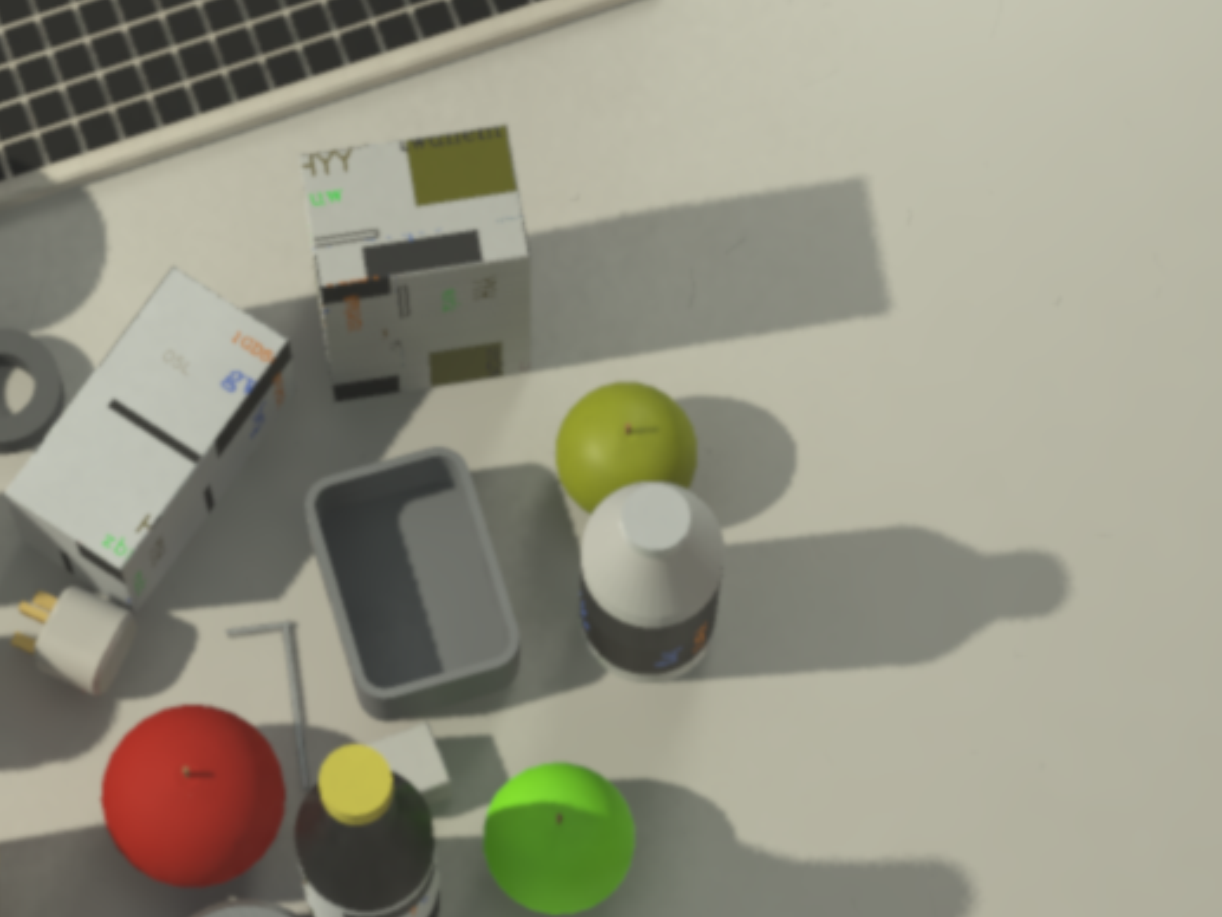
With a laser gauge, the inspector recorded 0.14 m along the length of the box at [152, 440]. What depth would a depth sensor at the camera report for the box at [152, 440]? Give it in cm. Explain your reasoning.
Physical size ≈ 14.0 cm (from the question)
Endpoints: (62, 563), (244, 313)
Apparent size = √((244 - 62)² + (563 - 313)²) = 309 px
Focal length ≈ 4560 px
Distance = focal length × physical size / apparent size = 4560 × 14.0 / 309 = 206.6 cm
